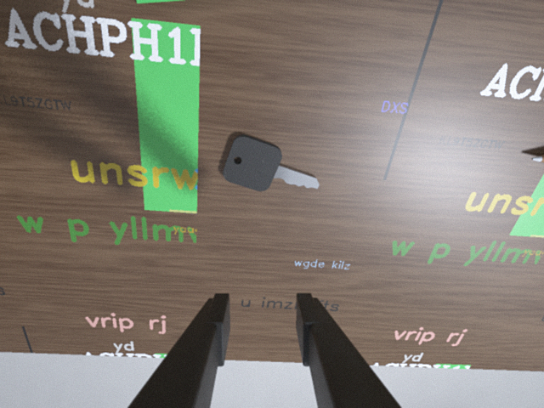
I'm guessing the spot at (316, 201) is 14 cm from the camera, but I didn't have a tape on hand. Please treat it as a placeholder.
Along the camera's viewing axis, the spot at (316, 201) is 18.1 cm out.
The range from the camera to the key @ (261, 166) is 16.5 cm.
